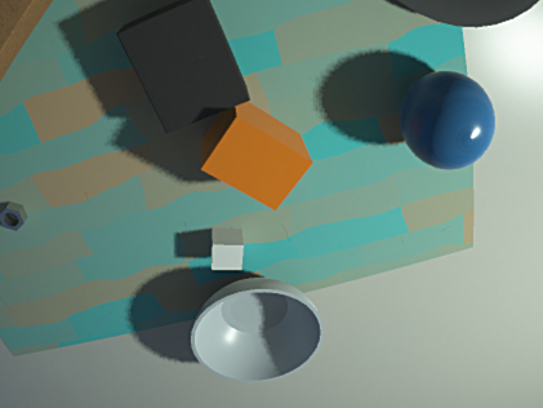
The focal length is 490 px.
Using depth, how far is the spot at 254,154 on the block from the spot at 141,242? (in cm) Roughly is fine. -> 14 centimetres
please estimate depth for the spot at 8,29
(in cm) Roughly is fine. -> 24 centimetres
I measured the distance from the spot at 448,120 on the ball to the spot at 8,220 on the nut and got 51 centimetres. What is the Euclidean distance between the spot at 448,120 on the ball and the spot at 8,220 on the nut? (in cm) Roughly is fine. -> 51 centimetres
